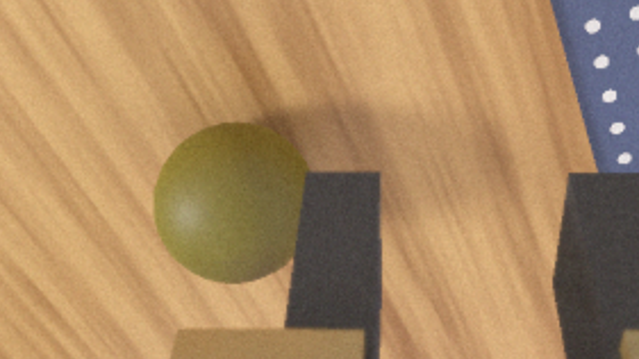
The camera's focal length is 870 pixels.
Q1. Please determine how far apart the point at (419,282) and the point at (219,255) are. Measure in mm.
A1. 89 mm

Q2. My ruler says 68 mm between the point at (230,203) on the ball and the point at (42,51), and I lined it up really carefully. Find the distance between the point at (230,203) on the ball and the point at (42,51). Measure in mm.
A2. 68 mm

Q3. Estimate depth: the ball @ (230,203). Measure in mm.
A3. 217 mm

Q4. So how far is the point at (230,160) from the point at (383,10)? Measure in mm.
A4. 55 mm

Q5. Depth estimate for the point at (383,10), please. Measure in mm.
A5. 223 mm

